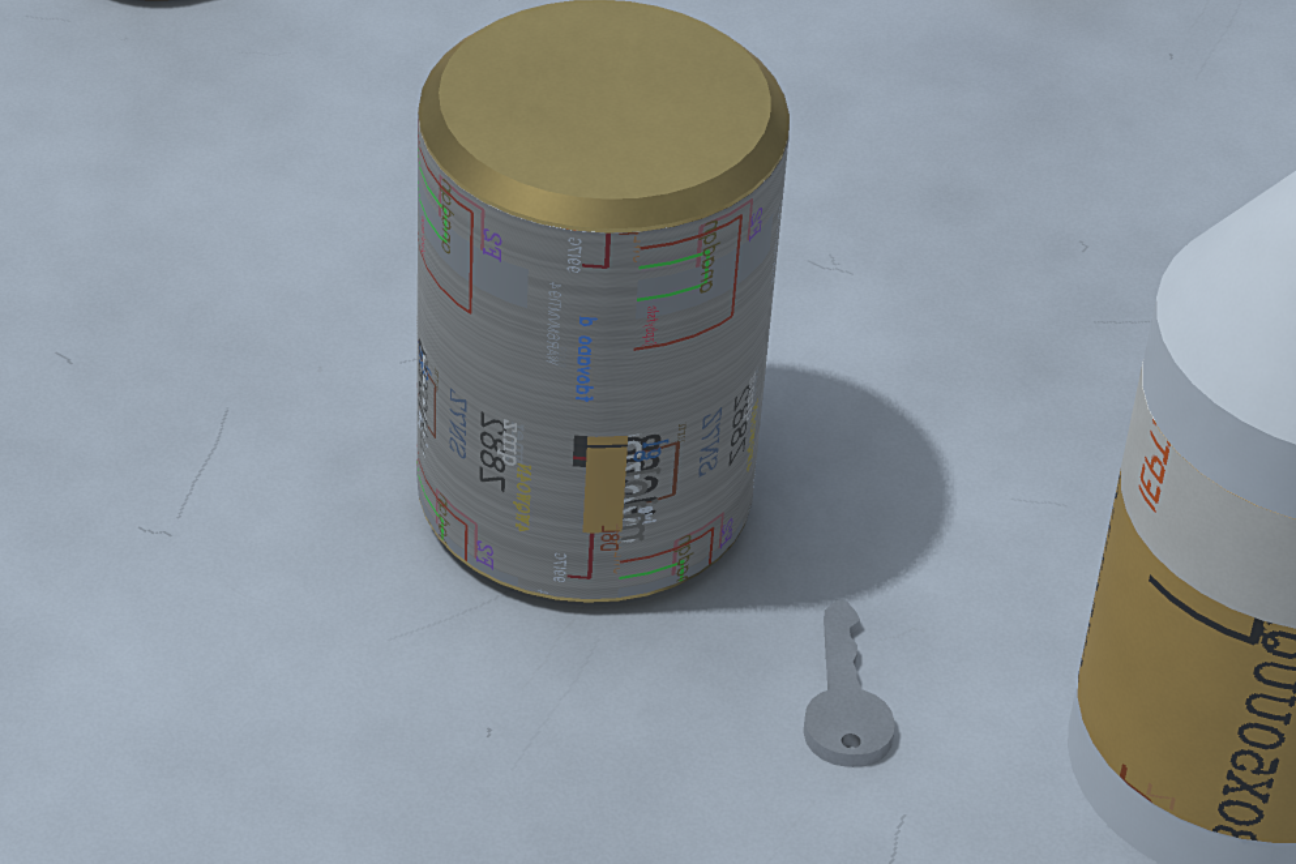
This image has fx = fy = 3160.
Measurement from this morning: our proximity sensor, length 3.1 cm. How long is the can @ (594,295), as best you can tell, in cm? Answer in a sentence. The longest visible dimension of the can @ (594,295) is 12.6 cm.
